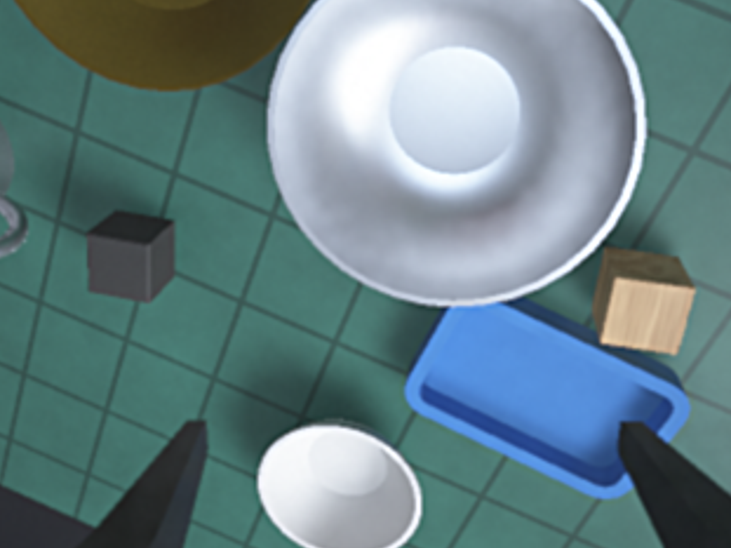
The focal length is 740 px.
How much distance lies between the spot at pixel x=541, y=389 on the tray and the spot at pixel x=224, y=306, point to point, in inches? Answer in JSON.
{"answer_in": 7.3}

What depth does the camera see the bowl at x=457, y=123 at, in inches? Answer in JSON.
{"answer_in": 14.1}

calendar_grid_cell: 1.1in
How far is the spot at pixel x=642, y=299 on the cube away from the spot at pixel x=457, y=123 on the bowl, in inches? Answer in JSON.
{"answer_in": 4.7}

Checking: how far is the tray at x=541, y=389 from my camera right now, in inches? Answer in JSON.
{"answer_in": 16.4}

